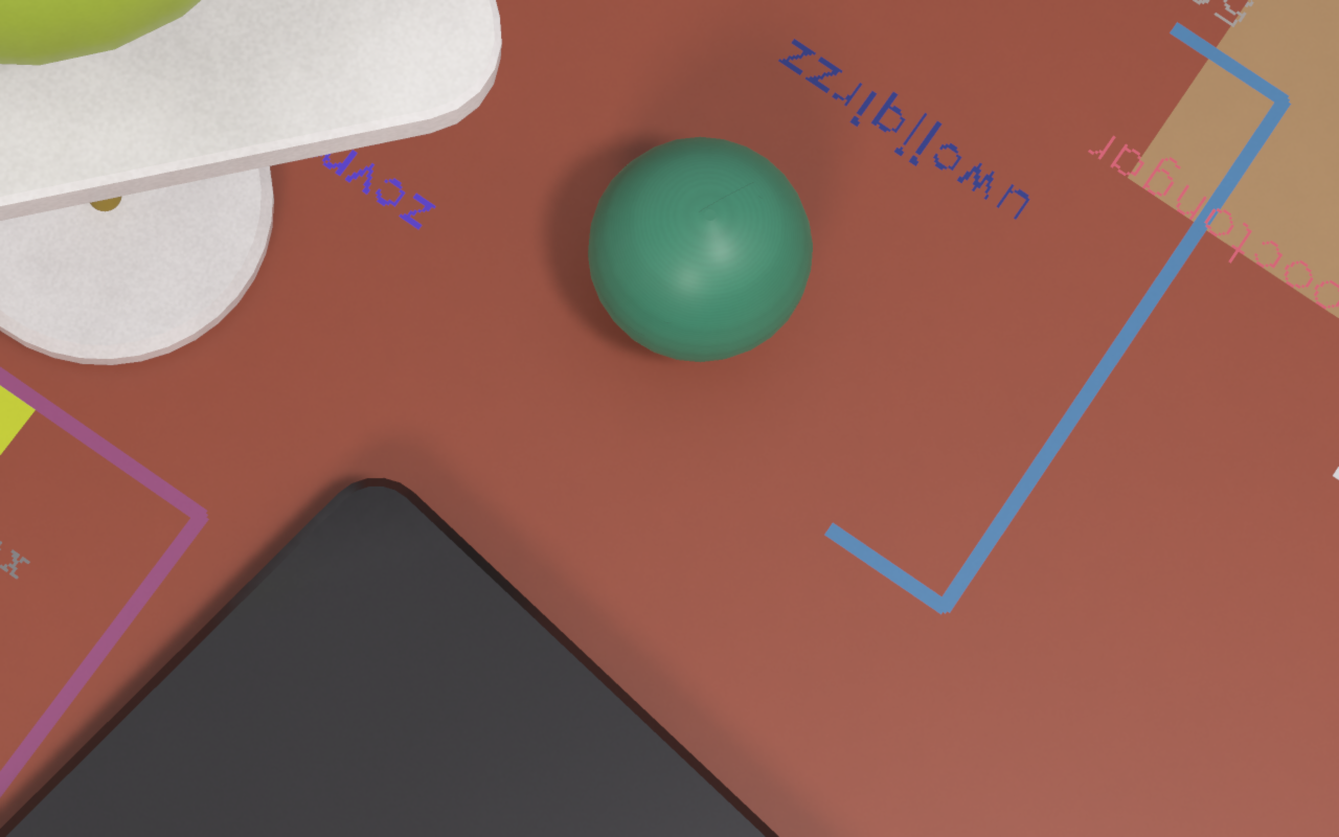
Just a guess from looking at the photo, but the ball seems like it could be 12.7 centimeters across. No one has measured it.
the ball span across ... 3.9 centimeters
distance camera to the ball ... 53.9 centimeters
